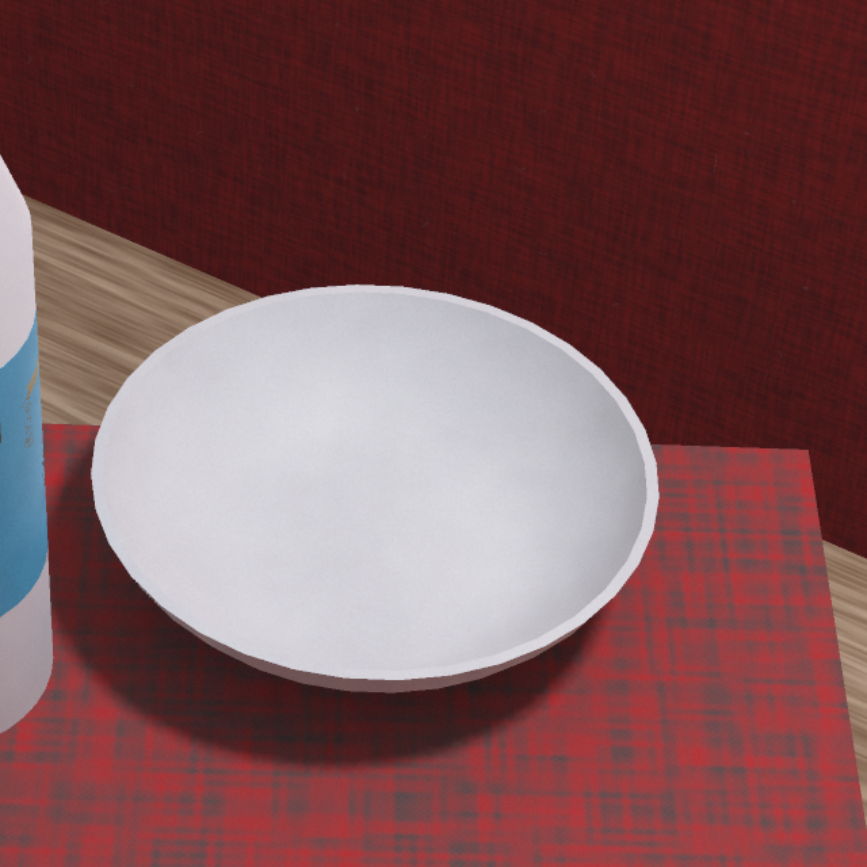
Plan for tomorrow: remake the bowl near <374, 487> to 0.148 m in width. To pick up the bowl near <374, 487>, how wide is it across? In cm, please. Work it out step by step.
Distance ≈ 71.6 cm
Edges: (94, 488), (657, 488)
Apparent size = 657 - 94 = 563 px
Focal length ≈ 2860 px
True size = distance × apparent size / focal length = 71.6 × 563 / 2860 = 14.1 cm
